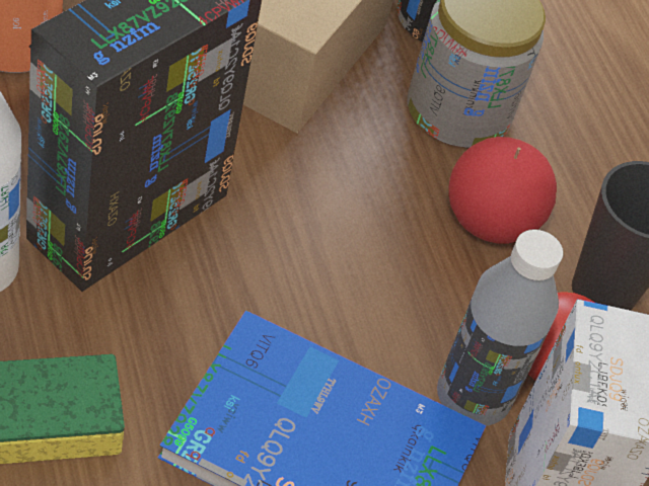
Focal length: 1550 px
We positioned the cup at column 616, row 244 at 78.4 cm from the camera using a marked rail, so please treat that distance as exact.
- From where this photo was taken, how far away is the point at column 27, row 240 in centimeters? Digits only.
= 80.3
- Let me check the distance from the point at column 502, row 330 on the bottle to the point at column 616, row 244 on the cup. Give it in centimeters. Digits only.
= 10.3
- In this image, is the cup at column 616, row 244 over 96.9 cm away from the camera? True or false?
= false
